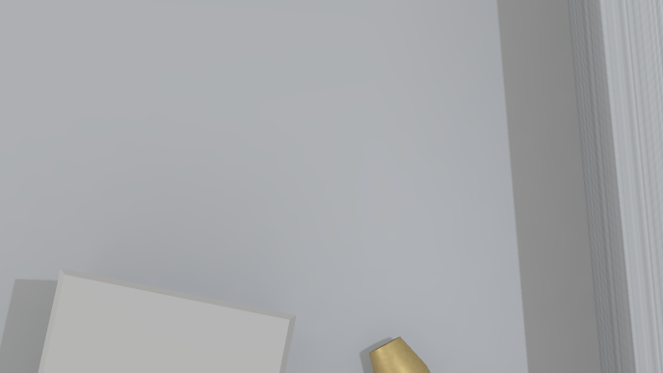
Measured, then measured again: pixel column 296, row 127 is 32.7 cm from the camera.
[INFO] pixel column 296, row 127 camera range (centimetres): 32.7
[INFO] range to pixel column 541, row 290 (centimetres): 32.6
